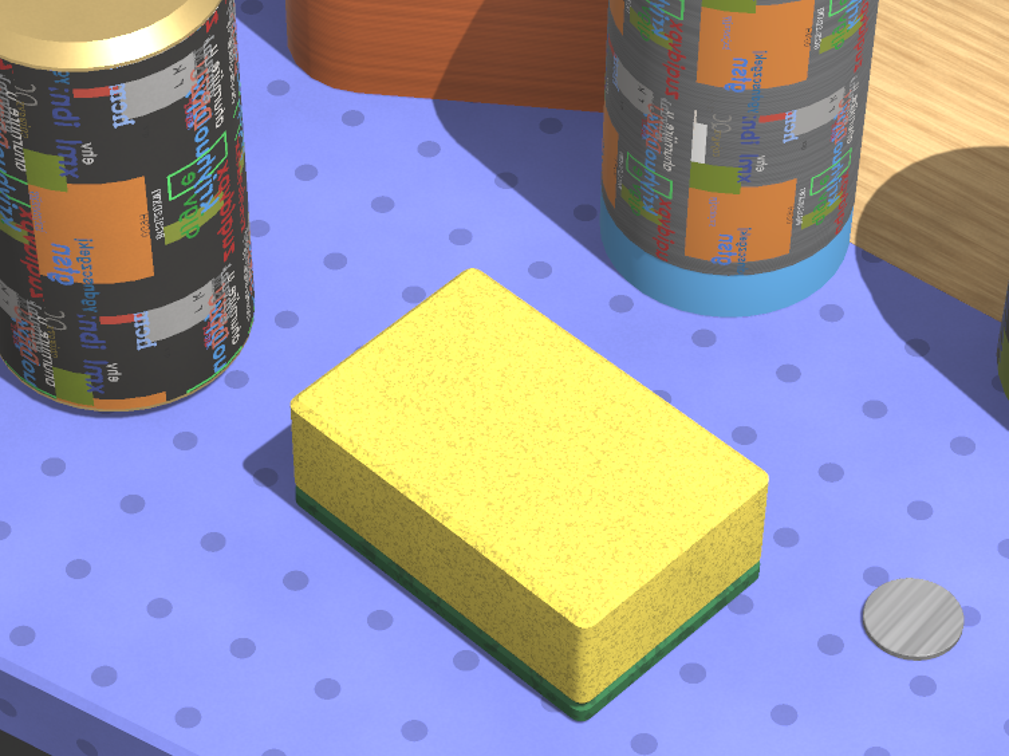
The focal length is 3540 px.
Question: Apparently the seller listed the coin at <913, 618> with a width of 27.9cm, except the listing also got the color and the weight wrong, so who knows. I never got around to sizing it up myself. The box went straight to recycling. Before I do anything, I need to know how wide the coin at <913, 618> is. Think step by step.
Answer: Distance from the camera ≈ 81.2 cm
Opposite edges: (863, 619), (962, 619)
Span in the image = 962 − 863 = 99 px
Real span = distance from the camera × span in the image / focal length = 81.2 × 99 / 3540 = 2.3 cm
